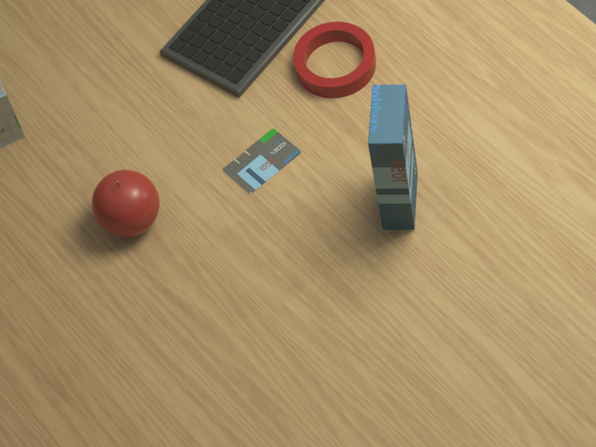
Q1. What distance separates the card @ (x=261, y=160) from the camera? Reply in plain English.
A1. The card @ (x=261, y=160) has a depth from the camera of 7.3 ft.

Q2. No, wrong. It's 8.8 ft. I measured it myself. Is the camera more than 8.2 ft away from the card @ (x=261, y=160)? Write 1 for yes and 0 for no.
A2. 1

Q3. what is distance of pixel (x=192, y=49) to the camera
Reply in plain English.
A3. The distance between the lens and pixel (x=192, y=49) is 9.1 ft.

